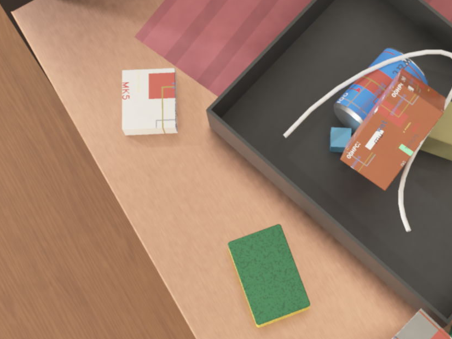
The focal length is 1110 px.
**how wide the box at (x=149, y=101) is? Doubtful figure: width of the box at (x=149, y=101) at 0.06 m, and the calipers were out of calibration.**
0.07 m

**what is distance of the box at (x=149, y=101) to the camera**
1.47 m

